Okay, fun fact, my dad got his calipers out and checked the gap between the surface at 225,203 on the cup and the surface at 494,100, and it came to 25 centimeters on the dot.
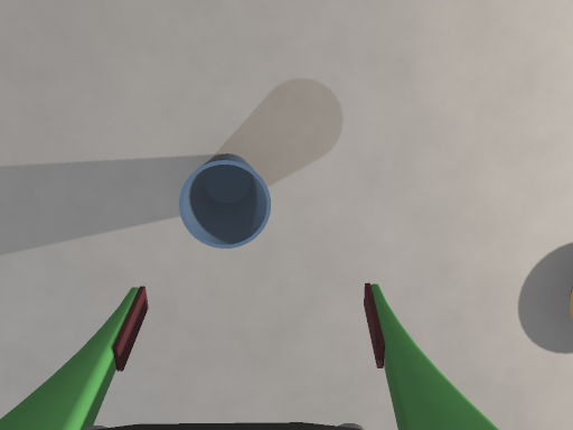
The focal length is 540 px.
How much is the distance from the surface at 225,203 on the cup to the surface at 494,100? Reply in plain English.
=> The stated value is 25 centimeters.
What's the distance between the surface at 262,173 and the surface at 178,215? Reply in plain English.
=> 8.3 centimeters
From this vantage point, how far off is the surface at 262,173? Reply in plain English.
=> 47.2 centimeters.
